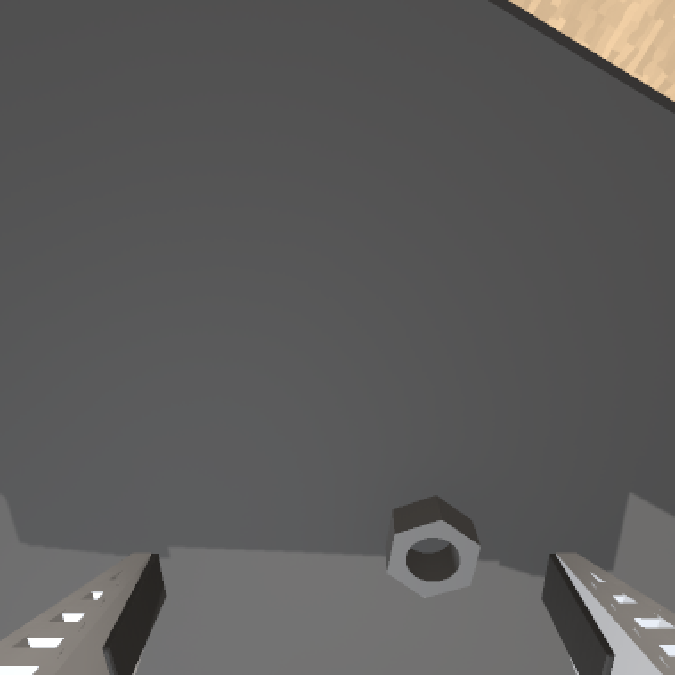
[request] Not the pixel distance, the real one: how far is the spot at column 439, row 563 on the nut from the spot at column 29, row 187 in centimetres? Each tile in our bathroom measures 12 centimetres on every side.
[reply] About 10.3 cm
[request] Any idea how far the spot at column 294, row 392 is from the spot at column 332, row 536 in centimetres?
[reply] About 3.3 cm
